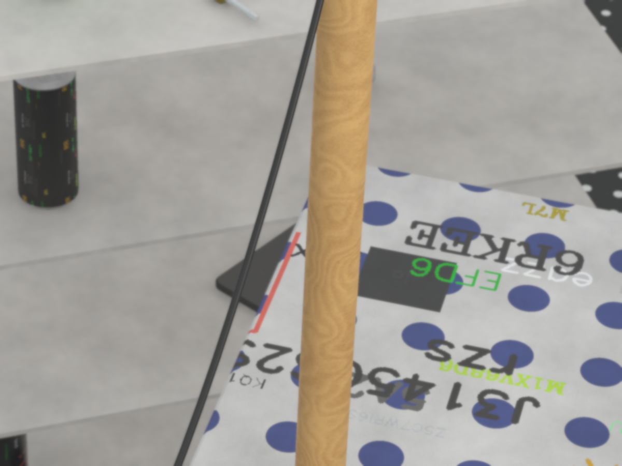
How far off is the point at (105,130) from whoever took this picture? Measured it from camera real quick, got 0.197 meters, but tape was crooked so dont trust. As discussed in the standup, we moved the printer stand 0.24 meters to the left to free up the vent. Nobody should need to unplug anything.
approximately 2.156 meters

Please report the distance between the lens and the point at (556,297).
approximately 1.49 meters

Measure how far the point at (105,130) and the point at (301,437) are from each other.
approximately 0.952 meters

